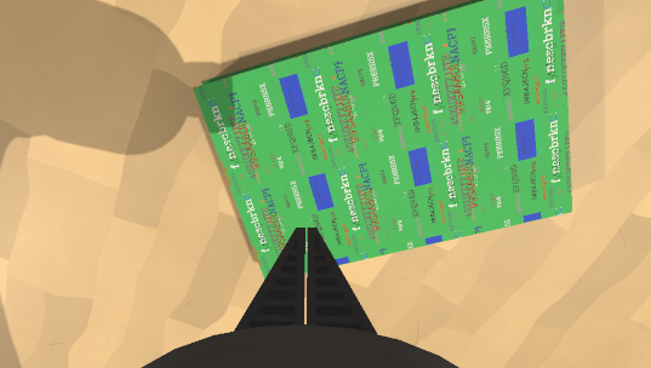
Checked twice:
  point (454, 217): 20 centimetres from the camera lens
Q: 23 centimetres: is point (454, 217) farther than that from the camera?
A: No.
